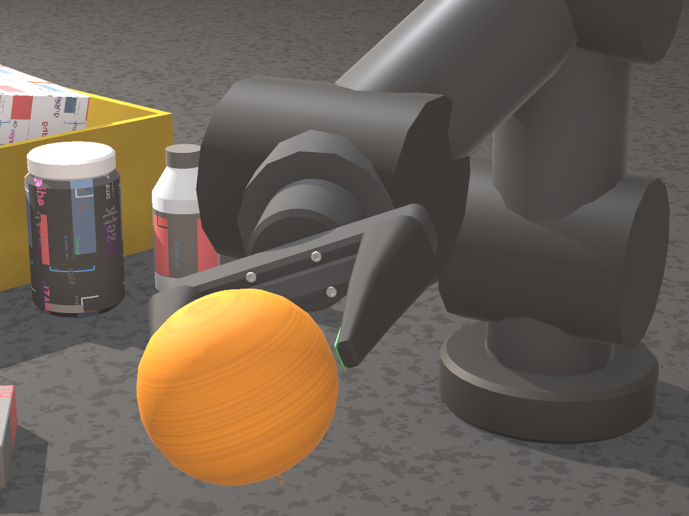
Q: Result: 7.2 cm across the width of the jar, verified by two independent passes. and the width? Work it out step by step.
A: Actual span = 7.2 cm, as given
Answer: 7.2 cm
